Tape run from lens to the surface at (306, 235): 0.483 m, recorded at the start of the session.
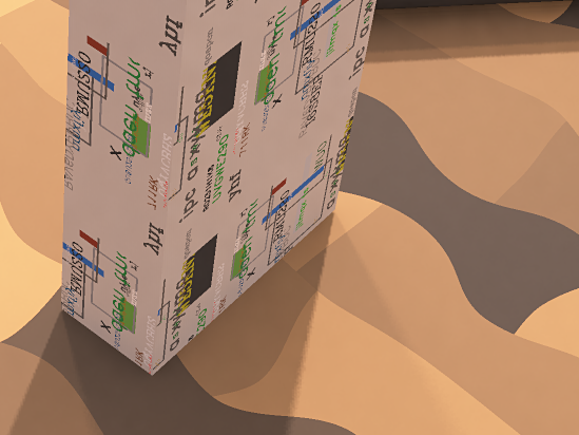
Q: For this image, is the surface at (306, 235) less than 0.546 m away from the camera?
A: Yes.
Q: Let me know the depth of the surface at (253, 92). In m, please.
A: 0.403 m.
